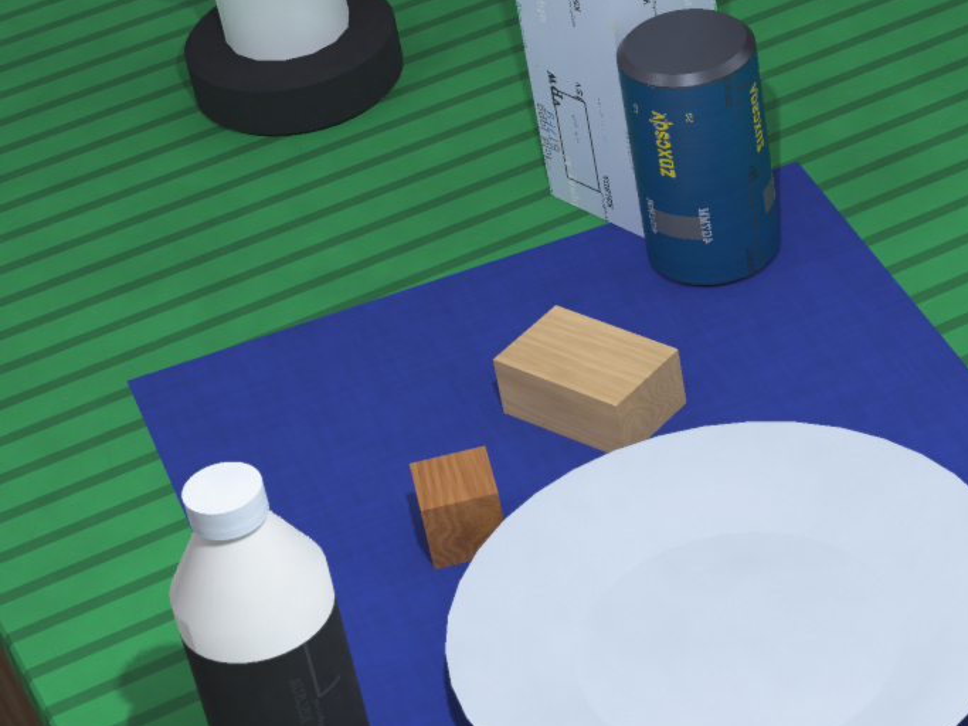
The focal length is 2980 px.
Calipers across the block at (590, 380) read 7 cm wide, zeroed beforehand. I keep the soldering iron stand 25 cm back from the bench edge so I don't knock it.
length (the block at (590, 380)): 10 cm
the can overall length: 17 cm
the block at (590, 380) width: 7 cm
